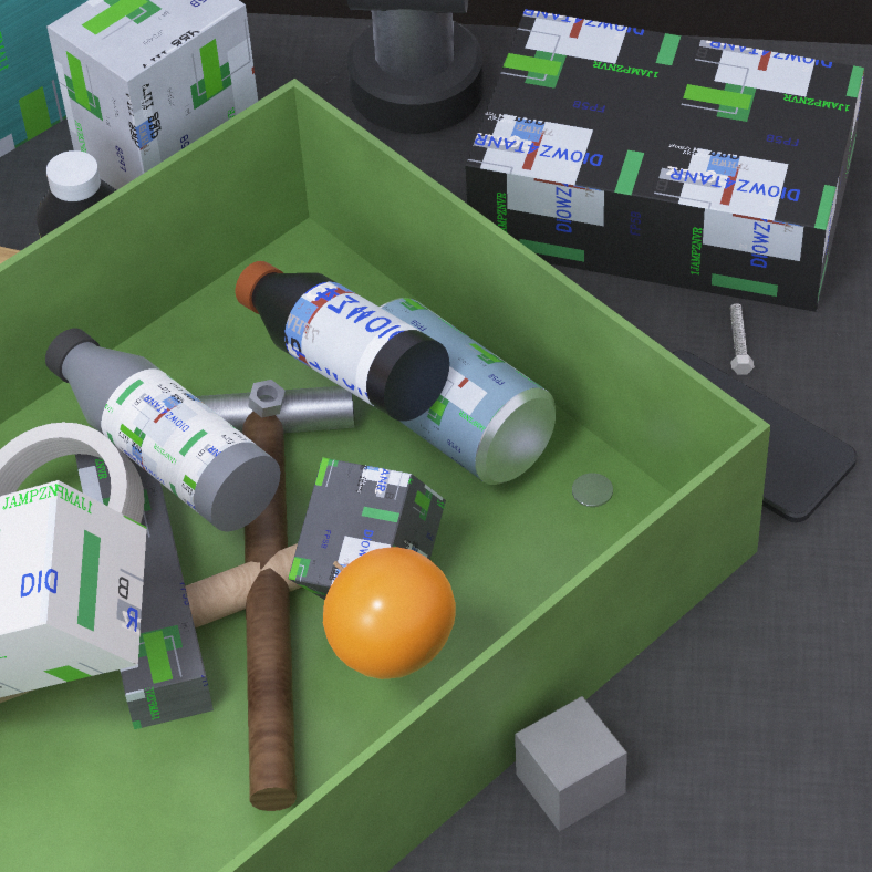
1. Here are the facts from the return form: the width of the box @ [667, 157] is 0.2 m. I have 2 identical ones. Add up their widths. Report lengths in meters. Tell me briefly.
That comes to 0.4 m.
